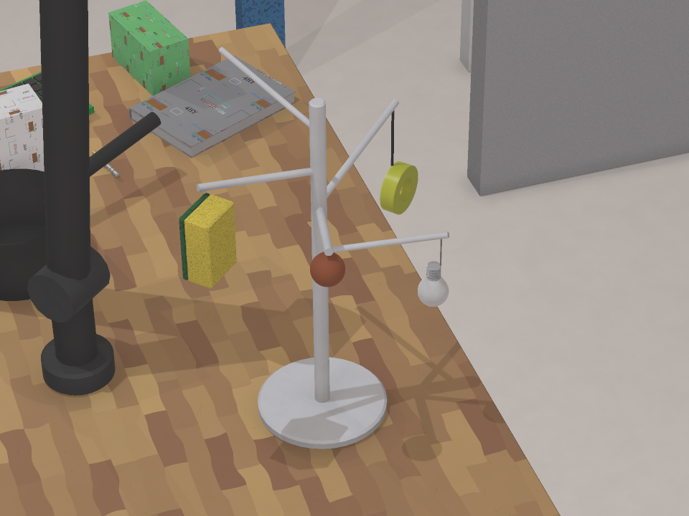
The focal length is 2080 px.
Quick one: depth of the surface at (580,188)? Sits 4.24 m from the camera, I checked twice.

4.24 m

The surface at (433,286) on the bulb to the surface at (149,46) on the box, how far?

~0.85 m

